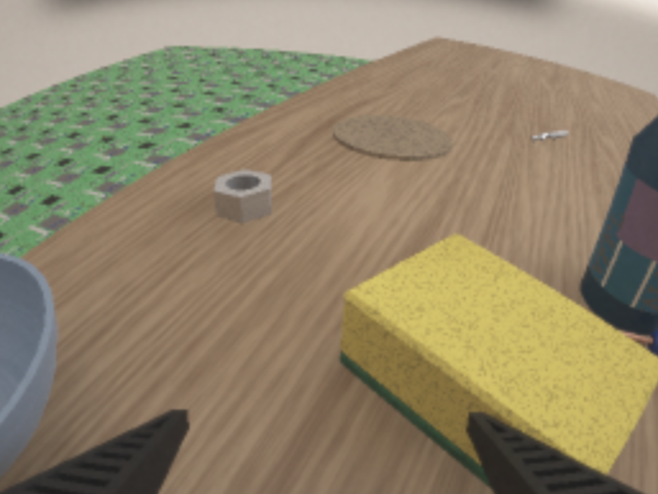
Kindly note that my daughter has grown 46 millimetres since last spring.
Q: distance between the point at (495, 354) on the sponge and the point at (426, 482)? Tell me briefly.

They're about 47 millimetres apart.

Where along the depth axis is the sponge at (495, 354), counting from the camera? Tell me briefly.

Looks like 137 millimetres.

